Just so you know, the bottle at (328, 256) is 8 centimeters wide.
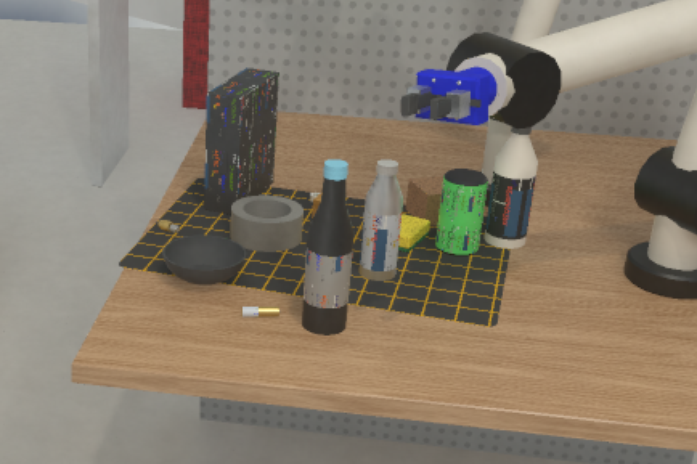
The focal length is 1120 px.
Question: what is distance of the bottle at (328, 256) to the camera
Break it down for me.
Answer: Real size = 8.0 cm, as given
Opposite edges: (308, 245), (353, 249)
Size in pixels = sqrt((353 - 308)^2 + (249 - 245)^2) = 45 px
Distance = focal length * real size / size in pixels = 1120 * 8.0 / 45 = 199.1 cm
